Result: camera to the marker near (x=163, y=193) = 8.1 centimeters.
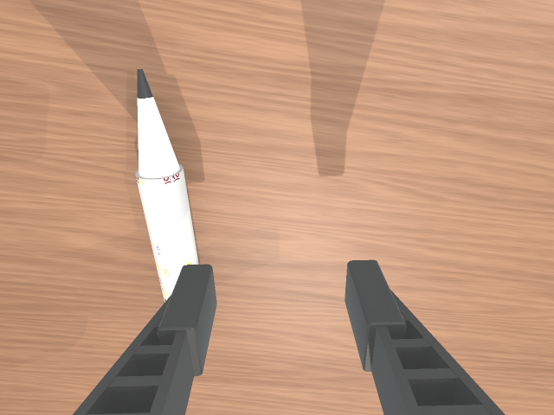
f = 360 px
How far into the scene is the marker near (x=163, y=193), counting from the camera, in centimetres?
8.1 centimeters

